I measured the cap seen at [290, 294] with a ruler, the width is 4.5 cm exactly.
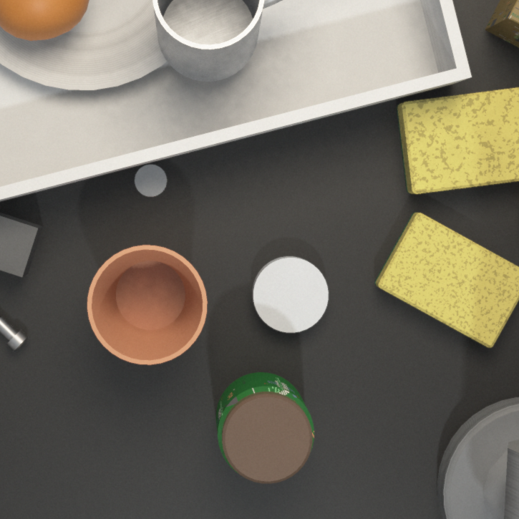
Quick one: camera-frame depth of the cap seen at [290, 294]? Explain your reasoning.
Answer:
Physical size = 4.5 cm (from the question)
Opposite edges: (263, 320), (316, 267)
Size in the image = √((316 - 263)² + (320 - 267)²) = 75 px
Focal length ≈ 1470 px
Depth = focal length · physical size / size in the image = 1470 · 4.5 / 75 = 88.2 cm
